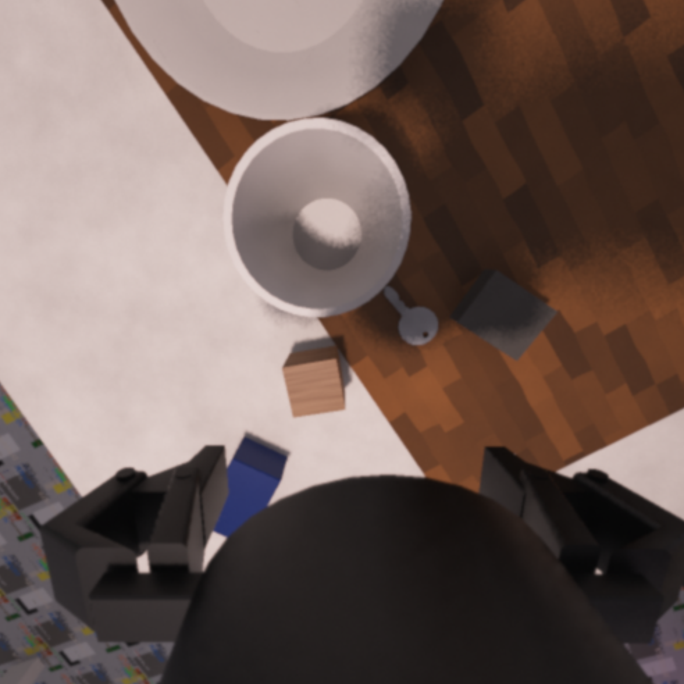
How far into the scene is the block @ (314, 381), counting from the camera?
8 in.
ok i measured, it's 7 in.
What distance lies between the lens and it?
7 in.
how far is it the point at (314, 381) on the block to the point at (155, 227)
5 in.
